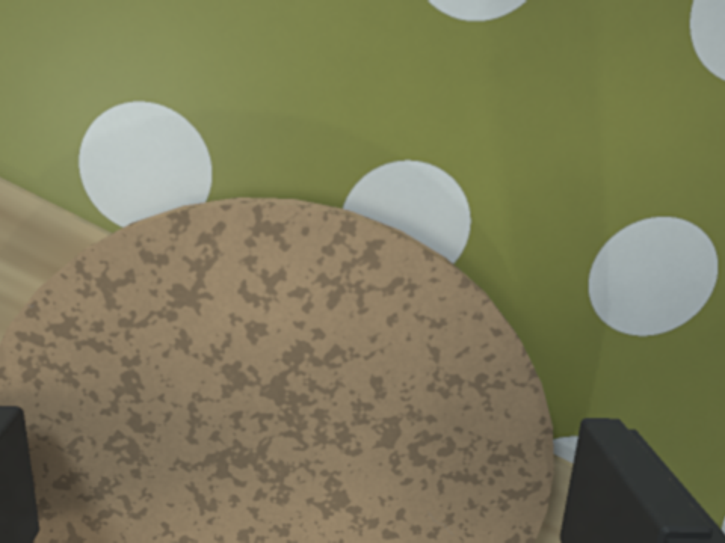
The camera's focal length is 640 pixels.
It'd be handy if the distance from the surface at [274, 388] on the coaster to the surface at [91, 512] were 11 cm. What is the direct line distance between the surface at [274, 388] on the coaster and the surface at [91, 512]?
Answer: ~4 cm
